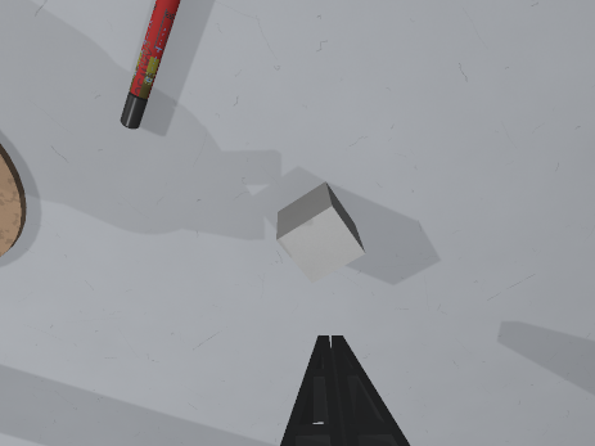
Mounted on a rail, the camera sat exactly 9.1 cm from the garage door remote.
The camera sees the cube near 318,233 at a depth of 15.6 cm.
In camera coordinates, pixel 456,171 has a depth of 17.5 cm.
